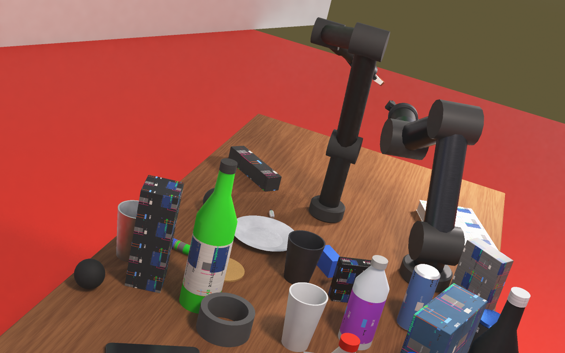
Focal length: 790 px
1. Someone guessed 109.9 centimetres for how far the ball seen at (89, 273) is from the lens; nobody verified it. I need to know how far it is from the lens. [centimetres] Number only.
144
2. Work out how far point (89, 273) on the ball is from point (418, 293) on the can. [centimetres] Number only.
63
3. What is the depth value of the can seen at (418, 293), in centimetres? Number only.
154.7
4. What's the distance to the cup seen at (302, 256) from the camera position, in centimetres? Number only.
160.8
